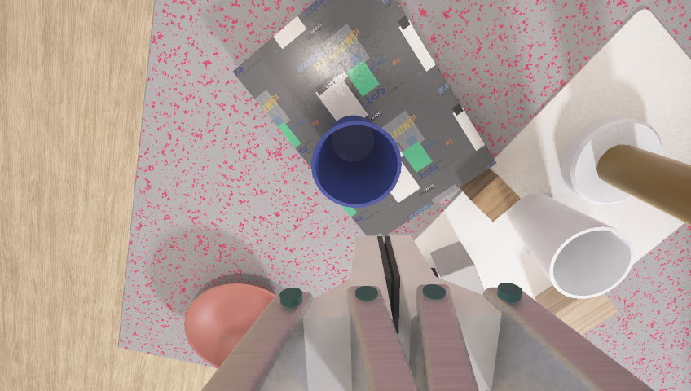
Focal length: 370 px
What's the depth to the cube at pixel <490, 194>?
Around 35.9 cm.
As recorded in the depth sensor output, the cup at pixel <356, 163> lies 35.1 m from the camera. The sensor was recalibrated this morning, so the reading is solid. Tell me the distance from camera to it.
35.1 m can't be right. It looks like about 35.1 cm.
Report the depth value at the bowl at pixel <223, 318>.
Approximately 45.1 cm.
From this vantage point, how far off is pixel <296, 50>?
Roughly 32.2 cm.
